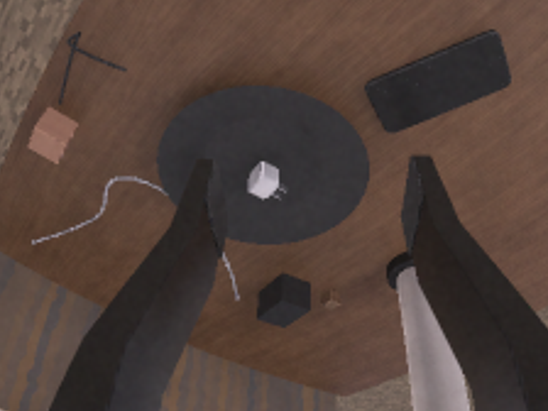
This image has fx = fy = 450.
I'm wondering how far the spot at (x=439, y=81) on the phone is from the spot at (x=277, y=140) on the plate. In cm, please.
roughly 17.7 cm
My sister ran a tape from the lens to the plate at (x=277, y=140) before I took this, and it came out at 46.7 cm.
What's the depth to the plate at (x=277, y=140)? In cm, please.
46.7 cm
